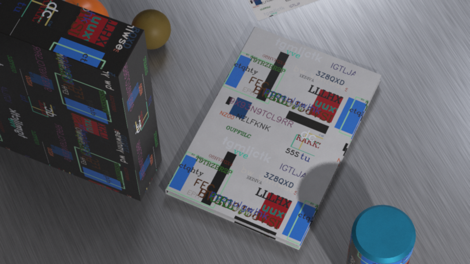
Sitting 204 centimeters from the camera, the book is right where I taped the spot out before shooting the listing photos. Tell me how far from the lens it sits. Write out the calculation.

Depth = 204.0 cm (your figure)
No estimate is needed, so the answer is 204.0 cm.
